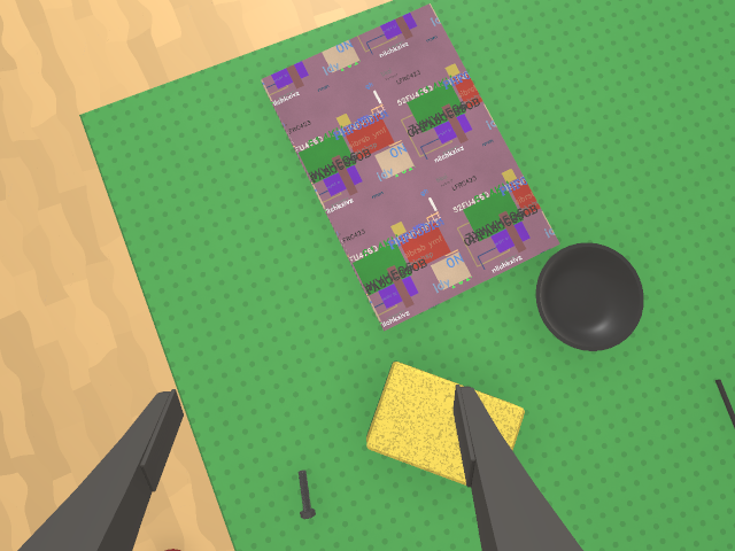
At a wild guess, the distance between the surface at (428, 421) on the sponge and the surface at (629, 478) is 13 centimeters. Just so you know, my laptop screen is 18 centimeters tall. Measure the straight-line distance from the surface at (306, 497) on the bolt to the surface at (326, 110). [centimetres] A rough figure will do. ~28 centimeters
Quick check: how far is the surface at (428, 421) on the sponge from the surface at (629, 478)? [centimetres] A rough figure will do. About 16 centimeters.
